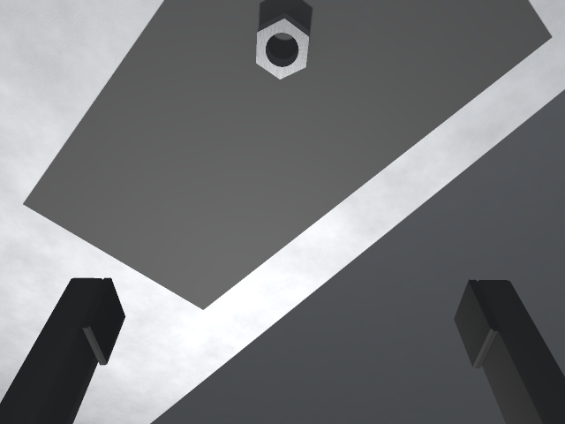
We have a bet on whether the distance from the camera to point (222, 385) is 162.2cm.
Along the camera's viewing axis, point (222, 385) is 204.3cm out.
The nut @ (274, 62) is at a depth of 32.5cm.
